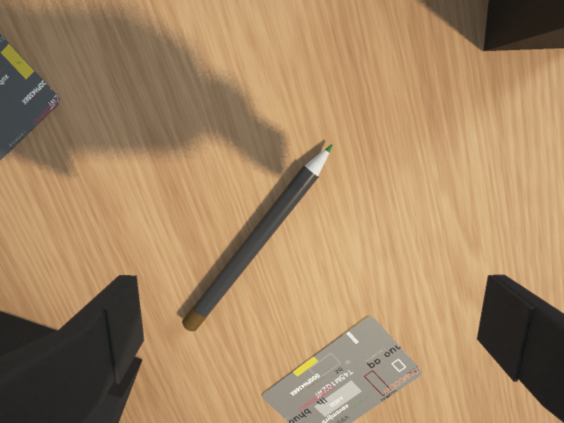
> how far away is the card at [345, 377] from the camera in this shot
22.1 cm.
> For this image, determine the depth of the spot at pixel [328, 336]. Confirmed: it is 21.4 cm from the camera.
21.4 cm.
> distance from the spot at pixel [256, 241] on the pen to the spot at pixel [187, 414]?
12.9 cm.
